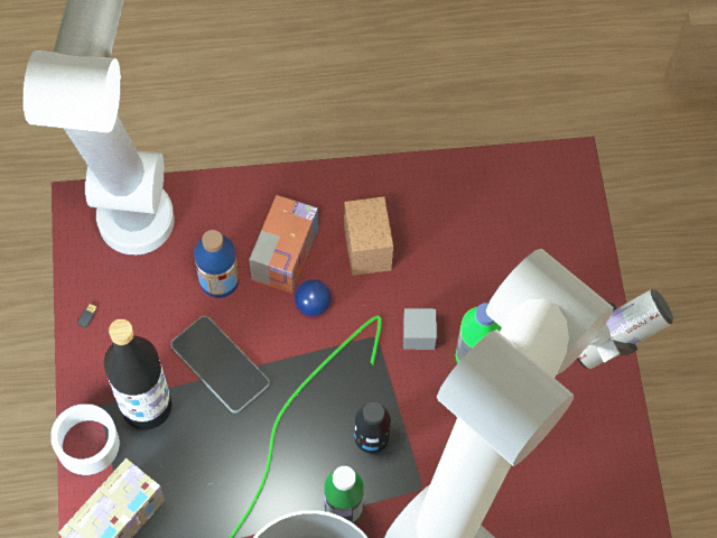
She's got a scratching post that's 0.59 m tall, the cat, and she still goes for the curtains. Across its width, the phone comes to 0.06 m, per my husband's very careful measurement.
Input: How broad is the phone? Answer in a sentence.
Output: For the phone, the width is 0.06 m.
